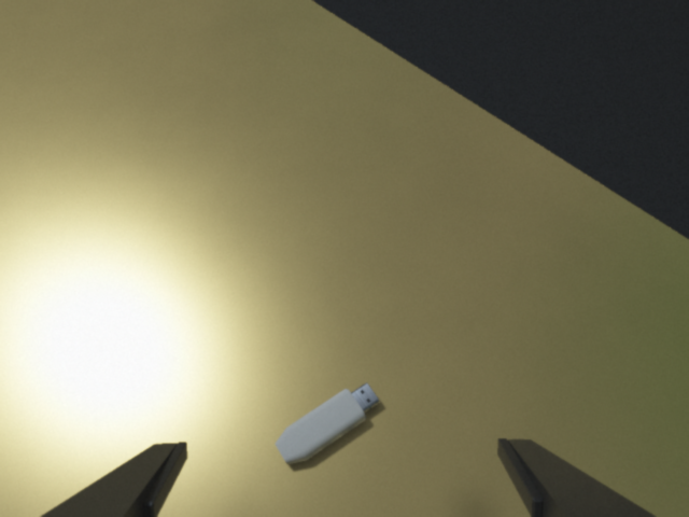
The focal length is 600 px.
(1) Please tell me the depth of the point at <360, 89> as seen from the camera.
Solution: 11.1 in
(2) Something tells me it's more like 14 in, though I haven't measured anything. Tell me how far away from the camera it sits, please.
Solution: 11.1 in
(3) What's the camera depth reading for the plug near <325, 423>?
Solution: 7.8 in
